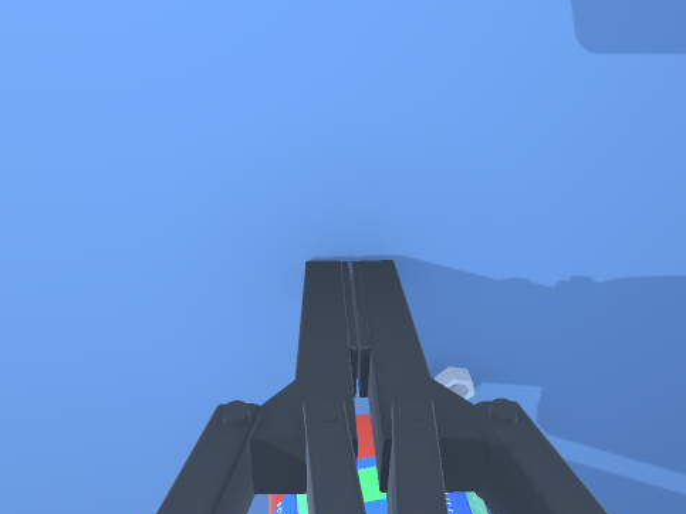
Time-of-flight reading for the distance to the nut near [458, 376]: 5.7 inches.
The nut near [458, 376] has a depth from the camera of 5.7 inches.
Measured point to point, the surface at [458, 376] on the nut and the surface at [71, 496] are 4.2 inches apart.
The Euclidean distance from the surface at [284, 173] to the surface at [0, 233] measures 2.2 inches.
